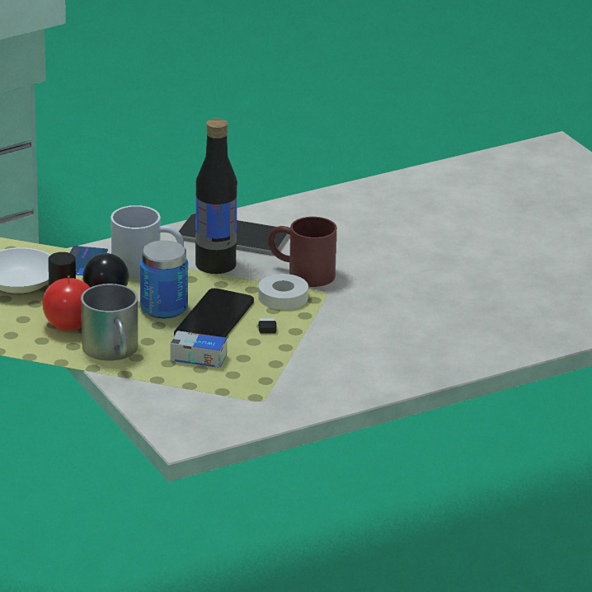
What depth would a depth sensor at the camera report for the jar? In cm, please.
391
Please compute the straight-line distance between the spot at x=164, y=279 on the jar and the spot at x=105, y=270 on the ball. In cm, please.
10
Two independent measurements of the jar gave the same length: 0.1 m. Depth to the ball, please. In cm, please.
360
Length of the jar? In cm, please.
10
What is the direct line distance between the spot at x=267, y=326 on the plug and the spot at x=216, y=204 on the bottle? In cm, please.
19
